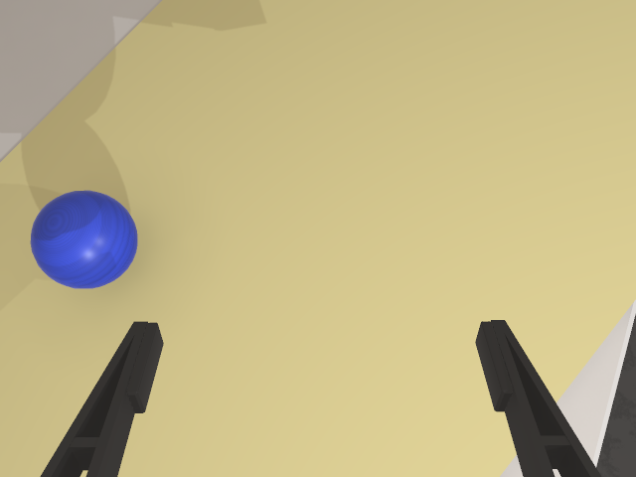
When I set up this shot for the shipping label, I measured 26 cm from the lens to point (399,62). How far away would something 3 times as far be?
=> 78 cm.
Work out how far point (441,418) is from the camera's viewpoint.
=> 20.3 cm.
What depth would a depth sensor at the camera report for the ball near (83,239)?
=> 21.7 cm.
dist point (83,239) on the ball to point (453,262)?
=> 14.9 cm.
